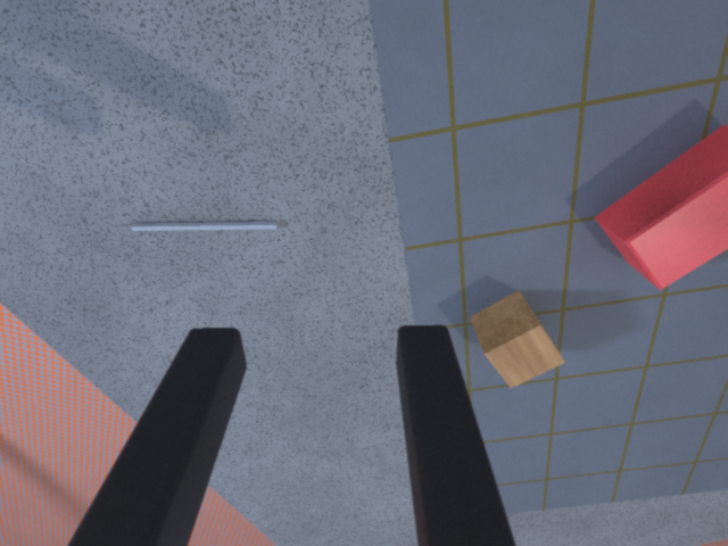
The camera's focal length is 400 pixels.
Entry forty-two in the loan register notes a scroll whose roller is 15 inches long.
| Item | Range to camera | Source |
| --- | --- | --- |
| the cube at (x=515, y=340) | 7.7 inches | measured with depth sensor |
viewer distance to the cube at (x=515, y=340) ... 7.7 inches
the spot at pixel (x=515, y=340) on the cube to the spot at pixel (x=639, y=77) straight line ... 4.9 inches
